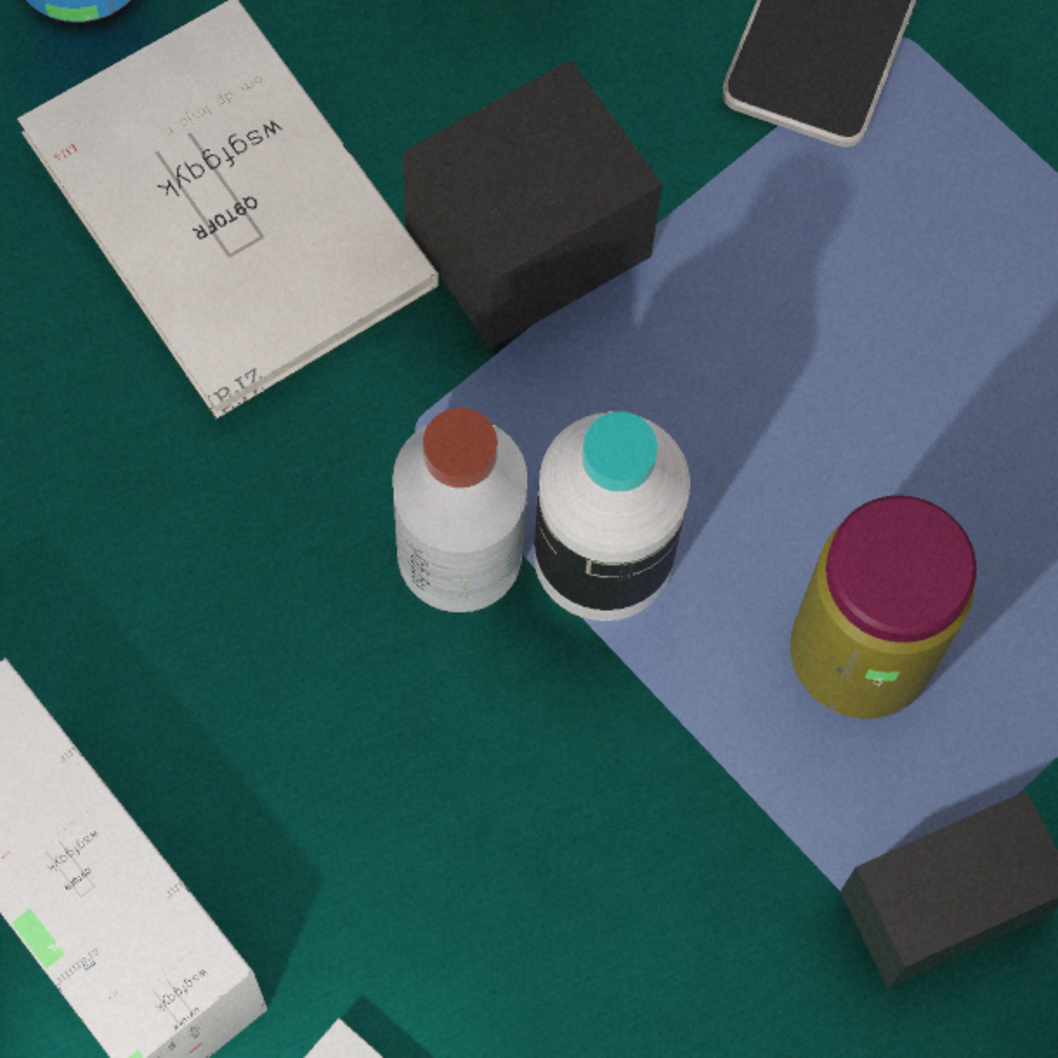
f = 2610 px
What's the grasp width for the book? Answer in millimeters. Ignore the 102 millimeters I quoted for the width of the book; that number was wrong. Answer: ~123 mm
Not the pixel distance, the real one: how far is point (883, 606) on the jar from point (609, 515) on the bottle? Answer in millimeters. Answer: ~117 mm
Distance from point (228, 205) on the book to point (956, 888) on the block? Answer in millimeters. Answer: ~456 mm
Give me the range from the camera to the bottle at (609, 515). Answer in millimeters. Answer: ~1072 mm
